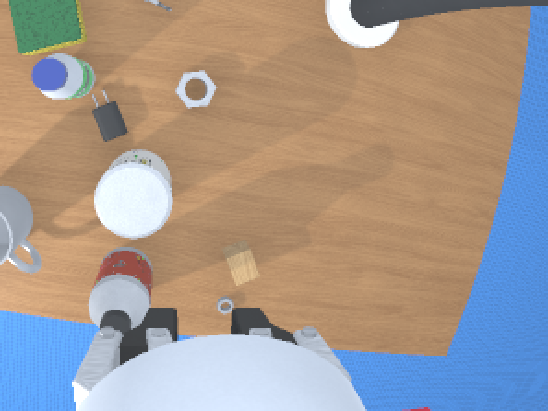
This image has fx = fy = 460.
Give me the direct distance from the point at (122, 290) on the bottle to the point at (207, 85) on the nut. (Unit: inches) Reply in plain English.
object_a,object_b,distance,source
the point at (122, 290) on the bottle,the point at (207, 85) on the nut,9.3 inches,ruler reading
The point at (122, 290) on the bottle and the point at (207, 85) on the nut are 9.3 inches apart.
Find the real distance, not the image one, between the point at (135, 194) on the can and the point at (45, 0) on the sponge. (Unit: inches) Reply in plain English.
The Euclidean distance from the point at (135, 194) on the can to the point at (45, 0) on the sponge measures 9.2 inches.
